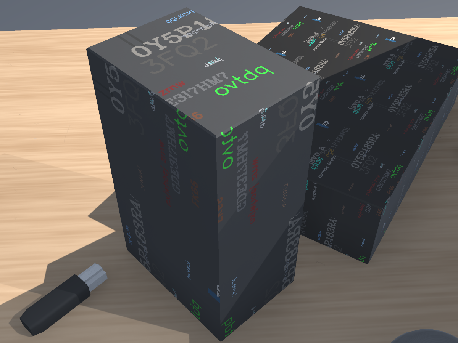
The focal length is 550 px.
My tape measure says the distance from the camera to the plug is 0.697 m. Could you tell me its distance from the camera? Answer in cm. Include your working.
Distance ≈ 69.7 cm (given)
Answer: 69.7 cm
